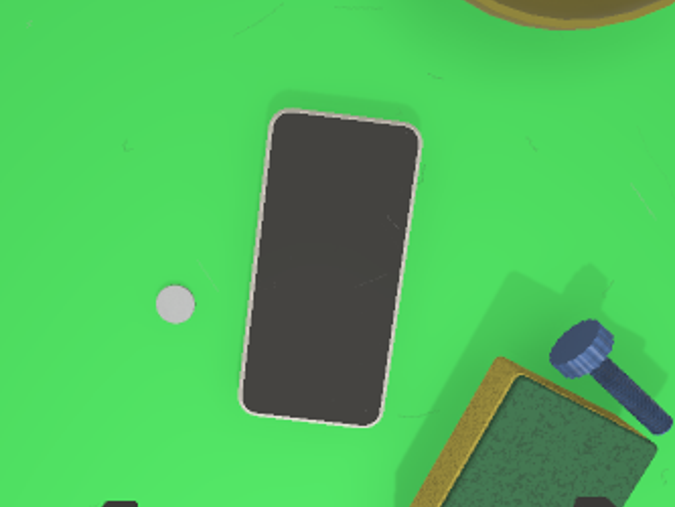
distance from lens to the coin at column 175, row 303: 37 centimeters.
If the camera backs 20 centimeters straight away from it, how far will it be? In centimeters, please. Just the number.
57
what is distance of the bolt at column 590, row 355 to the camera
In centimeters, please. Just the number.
36
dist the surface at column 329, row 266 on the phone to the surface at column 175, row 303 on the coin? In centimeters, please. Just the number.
9
